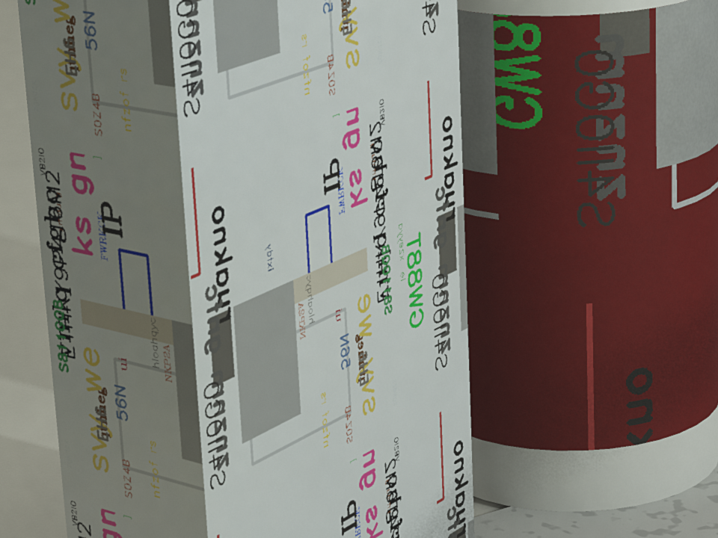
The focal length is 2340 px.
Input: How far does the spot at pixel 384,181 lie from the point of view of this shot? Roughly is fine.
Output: 18 in
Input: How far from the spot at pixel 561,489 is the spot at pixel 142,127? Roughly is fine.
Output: 6 in
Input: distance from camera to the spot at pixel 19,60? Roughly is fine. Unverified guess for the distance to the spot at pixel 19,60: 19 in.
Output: 39 in
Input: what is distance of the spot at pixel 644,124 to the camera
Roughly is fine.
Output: 20 in
